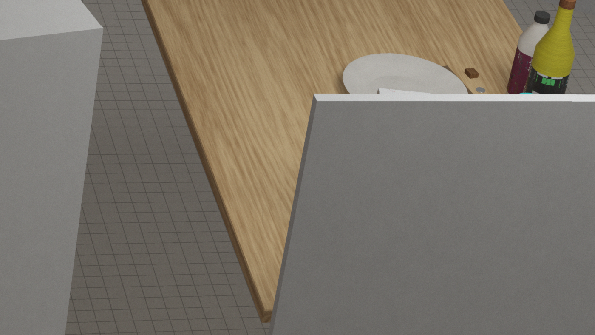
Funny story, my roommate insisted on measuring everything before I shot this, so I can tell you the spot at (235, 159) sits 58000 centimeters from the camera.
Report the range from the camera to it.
I think there's been a mix-up: it looks like 396 centimeters, not 58000 centimeters.
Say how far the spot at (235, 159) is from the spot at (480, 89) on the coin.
61 centimeters
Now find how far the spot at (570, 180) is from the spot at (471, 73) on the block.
89 centimeters
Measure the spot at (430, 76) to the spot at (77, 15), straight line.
136 centimeters
